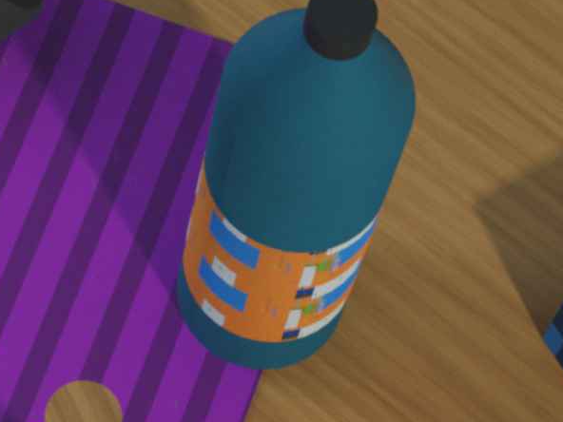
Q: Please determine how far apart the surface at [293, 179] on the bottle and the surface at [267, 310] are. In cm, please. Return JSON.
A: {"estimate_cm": 15.1}
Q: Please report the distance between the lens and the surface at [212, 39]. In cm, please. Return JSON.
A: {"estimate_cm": 146.7}
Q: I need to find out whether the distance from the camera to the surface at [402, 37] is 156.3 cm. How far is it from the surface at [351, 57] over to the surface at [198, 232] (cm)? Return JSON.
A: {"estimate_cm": 19.9}
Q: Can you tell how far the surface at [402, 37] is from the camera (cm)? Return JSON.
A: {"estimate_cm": 148.4}
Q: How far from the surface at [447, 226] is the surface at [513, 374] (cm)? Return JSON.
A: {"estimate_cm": 8.9}
